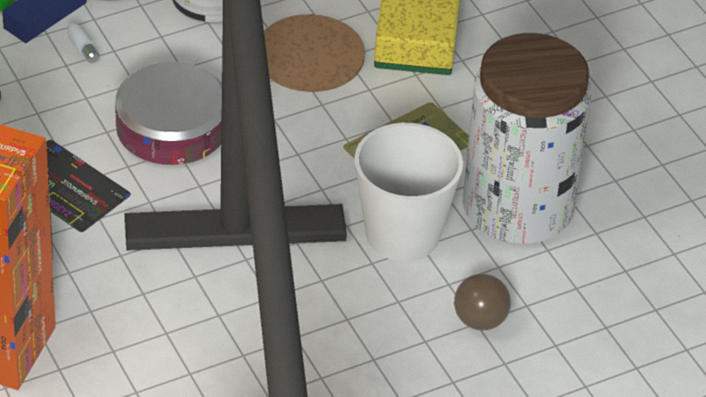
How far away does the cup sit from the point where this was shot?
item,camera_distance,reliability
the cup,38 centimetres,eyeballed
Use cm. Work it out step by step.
Actual span ≈ 9.7 cm
Opposite edges: (402, 123), (423, 257)
Span in the image = √((423 - 402)² + (257 - 123)²) = 136 px
Focal length ≈ 2620 px
Distance = focal length · actual span / span in the image = 2620 · 9.7 / 136 = 186.9 cm
